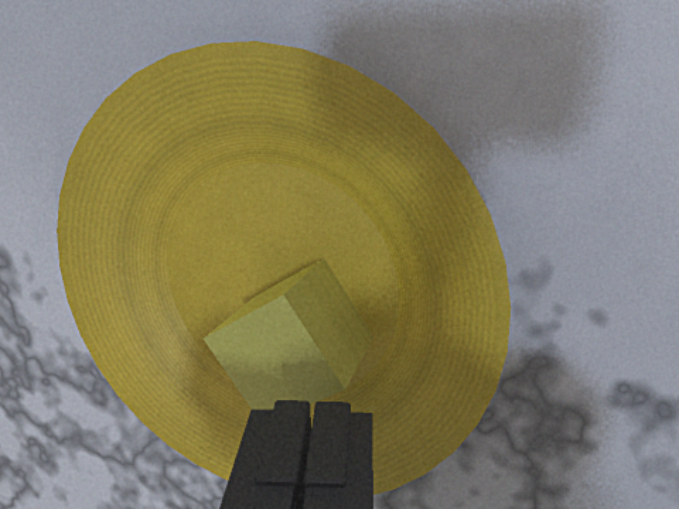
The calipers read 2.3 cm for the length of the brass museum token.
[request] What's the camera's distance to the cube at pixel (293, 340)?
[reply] 12.3 cm
